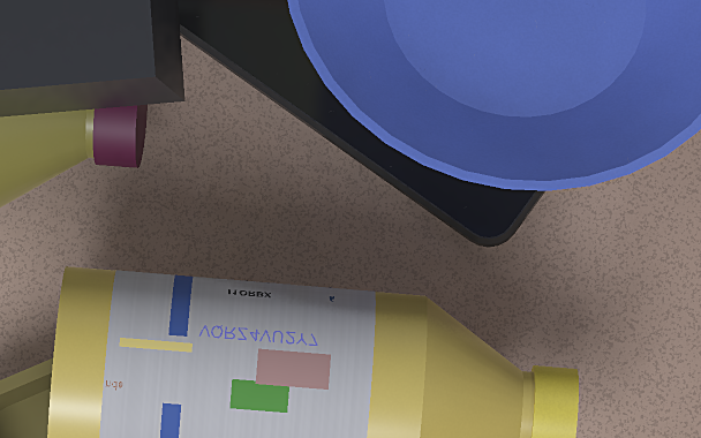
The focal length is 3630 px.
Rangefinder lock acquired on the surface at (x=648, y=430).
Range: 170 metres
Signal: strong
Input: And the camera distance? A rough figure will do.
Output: I think there's been a mix-up: it looks like 1.14 metres, not 170 metres.
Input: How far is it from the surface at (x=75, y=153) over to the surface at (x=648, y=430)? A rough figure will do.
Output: about 0.2 metres
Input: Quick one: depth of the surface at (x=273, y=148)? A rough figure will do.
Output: about 1.16 metres
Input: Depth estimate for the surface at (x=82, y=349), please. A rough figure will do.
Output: about 1.05 metres
